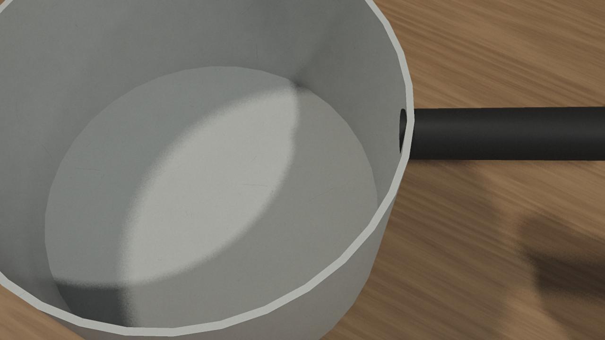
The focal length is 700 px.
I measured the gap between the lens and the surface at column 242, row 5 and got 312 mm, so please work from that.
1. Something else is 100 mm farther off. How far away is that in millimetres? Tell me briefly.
Going by the figure you gave, it's 412 mm.
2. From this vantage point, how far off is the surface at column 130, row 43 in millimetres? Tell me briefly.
The z-distance from the camera to the surface at column 130, row 43 is 323 mm.
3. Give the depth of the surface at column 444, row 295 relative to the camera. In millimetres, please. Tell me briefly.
Along the camera's viewing axis, the surface at column 444, row 295 is 304 mm out.
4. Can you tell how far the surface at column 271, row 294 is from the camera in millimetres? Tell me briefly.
The distance between the lens and the surface at column 271, row 294 is 302 mm.
